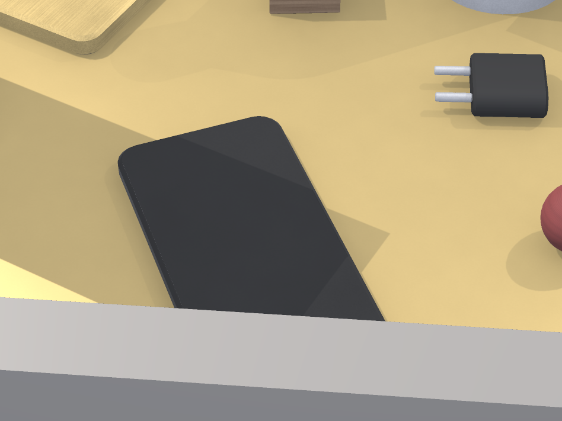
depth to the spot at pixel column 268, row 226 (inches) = 26.5
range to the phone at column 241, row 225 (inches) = 26.6
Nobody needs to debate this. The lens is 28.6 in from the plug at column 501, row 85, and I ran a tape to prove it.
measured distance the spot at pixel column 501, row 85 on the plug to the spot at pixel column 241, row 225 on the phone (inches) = 5.7
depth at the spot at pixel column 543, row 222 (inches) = 26
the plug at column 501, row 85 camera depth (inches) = 28.6
